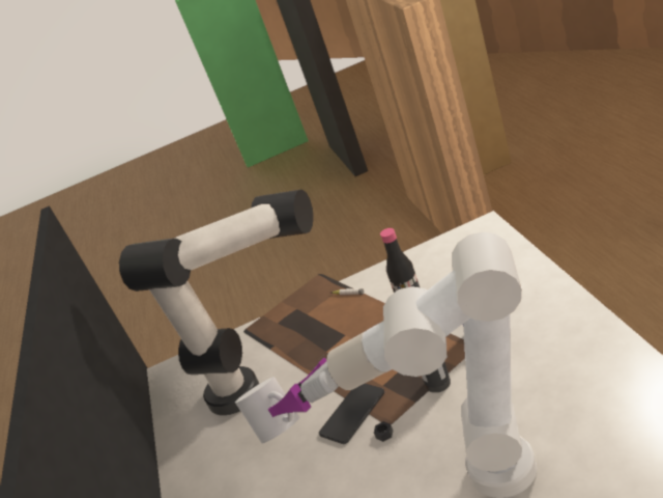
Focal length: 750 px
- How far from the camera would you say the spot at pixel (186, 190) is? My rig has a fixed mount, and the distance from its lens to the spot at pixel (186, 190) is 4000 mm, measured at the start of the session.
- 4000 mm.
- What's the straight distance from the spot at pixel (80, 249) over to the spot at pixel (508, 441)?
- 3256 mm.
